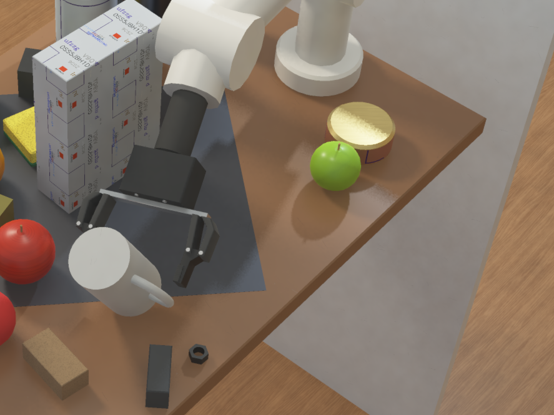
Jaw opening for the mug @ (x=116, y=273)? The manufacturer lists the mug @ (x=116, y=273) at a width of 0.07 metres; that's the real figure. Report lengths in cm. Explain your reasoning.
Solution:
Actual size = 7.0 cm (given)
Answer: 7.0 cm
